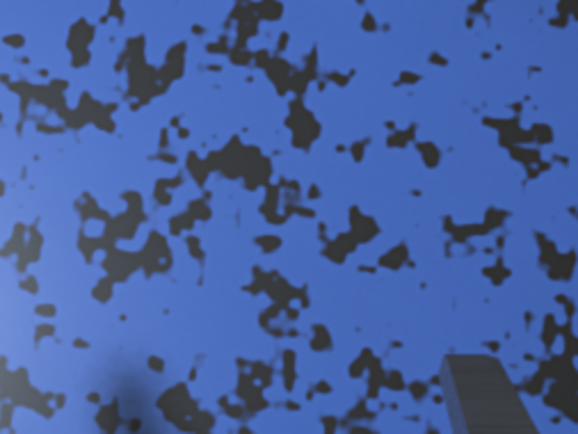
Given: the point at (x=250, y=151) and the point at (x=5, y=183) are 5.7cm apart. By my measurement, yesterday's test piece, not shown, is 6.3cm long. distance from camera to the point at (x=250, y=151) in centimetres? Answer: The depth of the point at (x=250, y=151) is 28.2cm.
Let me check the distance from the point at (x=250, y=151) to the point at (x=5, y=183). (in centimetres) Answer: The distance from the point at (x=250, y=151) to the point at (x=5, y=183) is 5.7cm.
